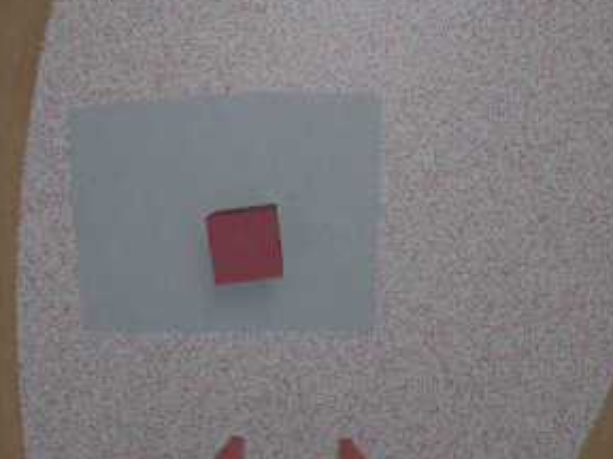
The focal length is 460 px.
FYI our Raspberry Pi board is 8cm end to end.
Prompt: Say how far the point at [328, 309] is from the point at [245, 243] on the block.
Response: 13cm.

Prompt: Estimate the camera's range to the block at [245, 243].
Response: 41cm.

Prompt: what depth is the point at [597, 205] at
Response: 49cm.

